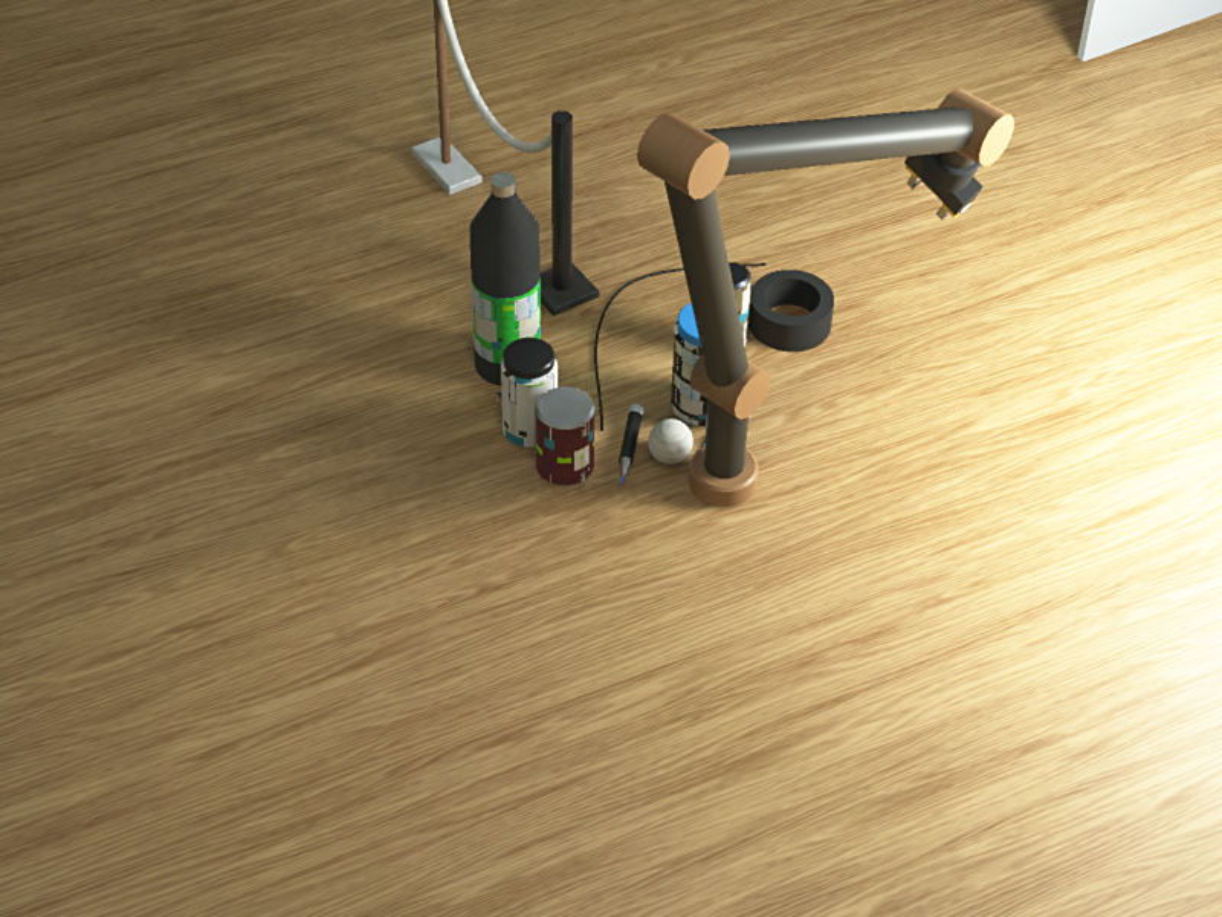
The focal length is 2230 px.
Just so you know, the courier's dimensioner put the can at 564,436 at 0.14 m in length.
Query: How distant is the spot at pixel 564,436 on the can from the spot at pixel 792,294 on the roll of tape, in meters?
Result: 0.53 m
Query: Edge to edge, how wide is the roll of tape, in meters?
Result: 0.13 m
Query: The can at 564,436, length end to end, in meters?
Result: 0.14 m
